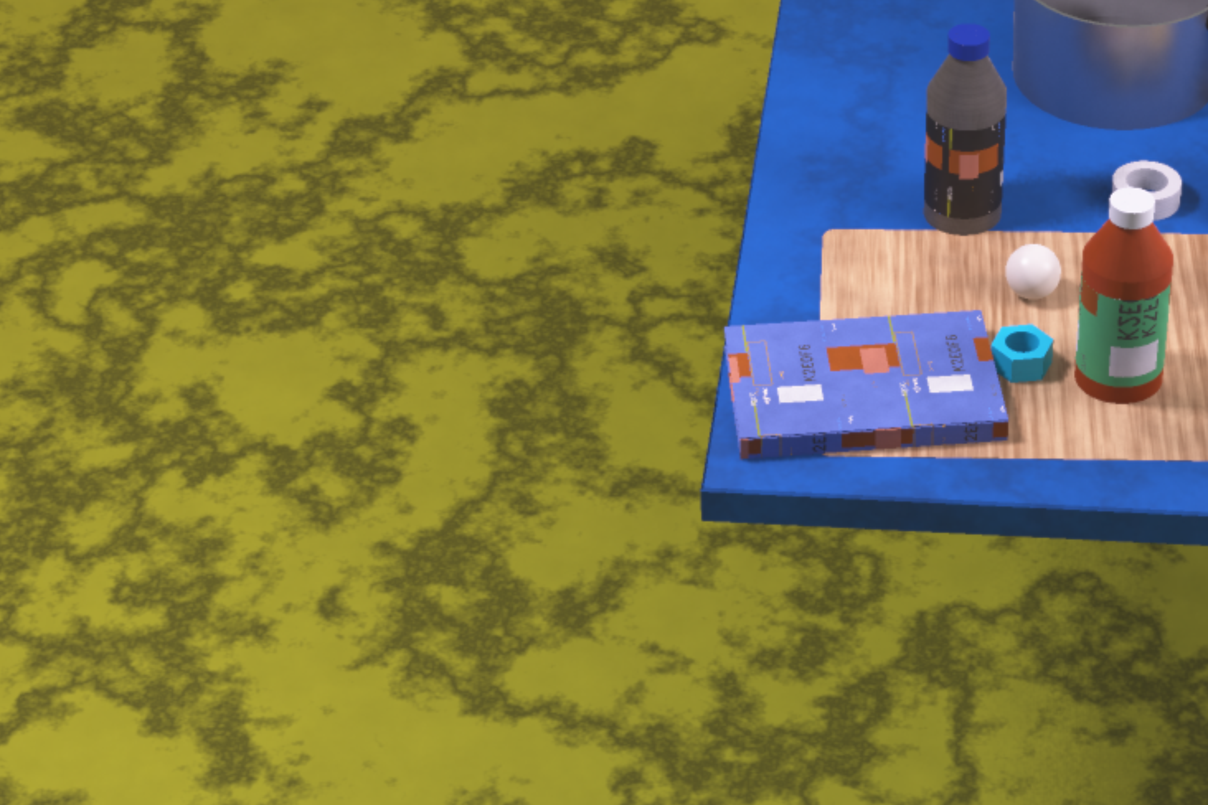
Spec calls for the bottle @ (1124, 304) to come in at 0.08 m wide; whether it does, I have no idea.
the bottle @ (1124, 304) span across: 0.06 m
